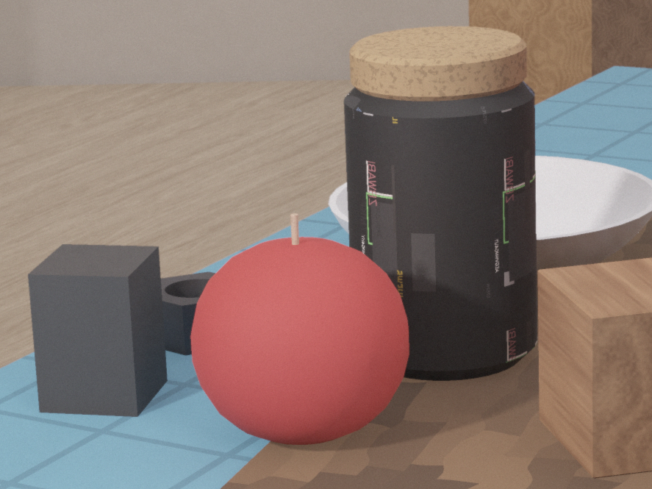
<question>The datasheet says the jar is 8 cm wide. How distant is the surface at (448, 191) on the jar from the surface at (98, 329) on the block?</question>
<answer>15.8 cm</answer>
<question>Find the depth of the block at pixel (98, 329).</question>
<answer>92.7 cm</answer>
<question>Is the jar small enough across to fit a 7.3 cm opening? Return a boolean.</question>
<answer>false</answer>
